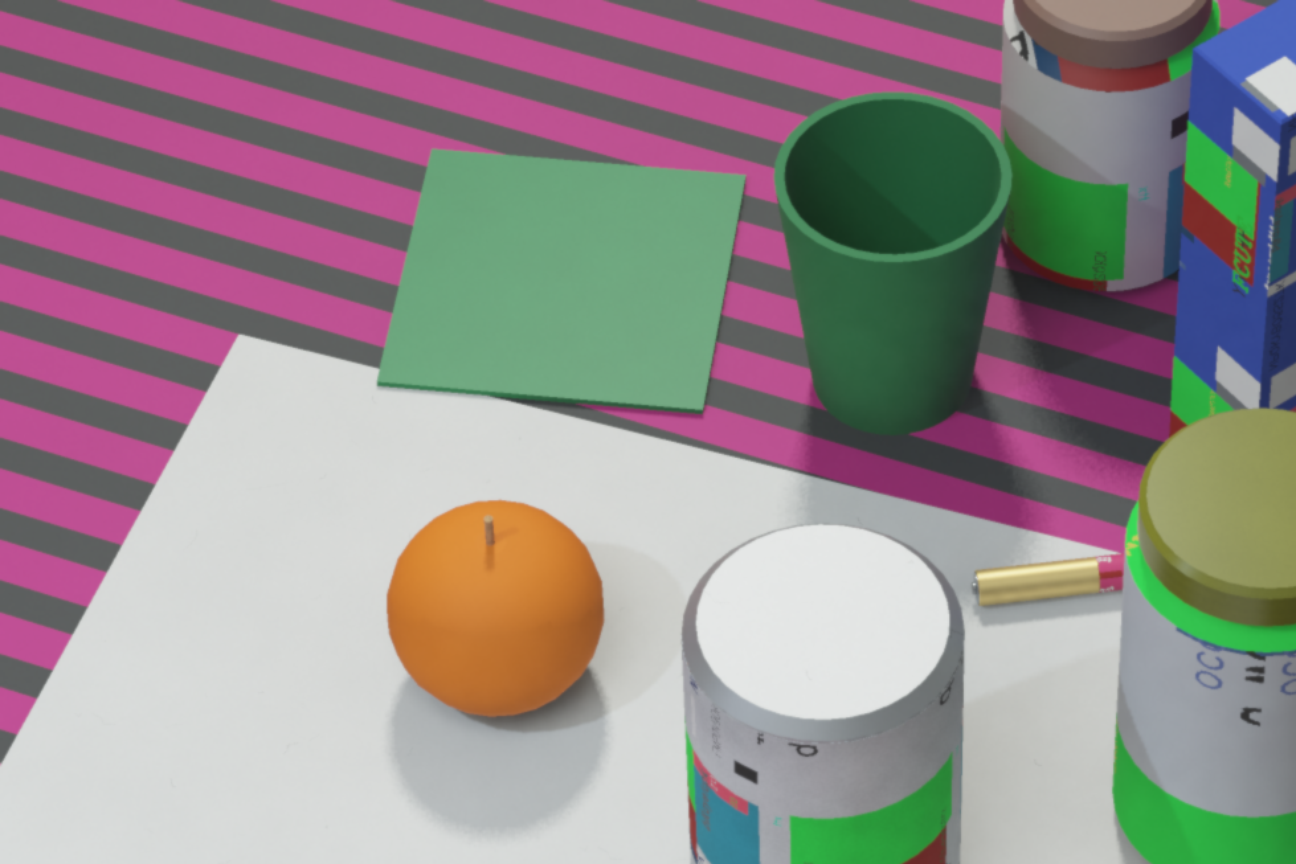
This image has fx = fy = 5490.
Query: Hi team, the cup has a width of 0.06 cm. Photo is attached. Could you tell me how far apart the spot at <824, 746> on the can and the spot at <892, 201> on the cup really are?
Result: 0.26 m
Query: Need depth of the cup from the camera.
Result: 1.62 m
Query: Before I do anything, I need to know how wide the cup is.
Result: That 0.06 cm doesn't fit this picture. I'd estimate 0.06 m.
